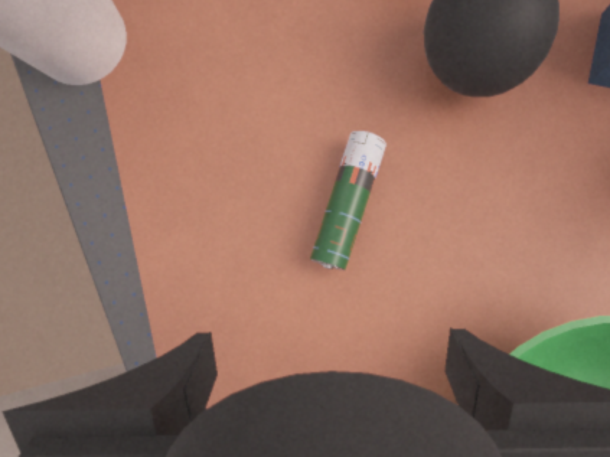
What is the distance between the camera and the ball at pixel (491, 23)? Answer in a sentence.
The depth is 17.4 cm.
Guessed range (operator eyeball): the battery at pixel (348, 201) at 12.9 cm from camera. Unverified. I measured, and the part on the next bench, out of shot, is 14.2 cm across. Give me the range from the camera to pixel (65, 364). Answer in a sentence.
I'd say 88.3 cm.
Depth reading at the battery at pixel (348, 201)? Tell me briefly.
Somewhere near 20.2 cm.
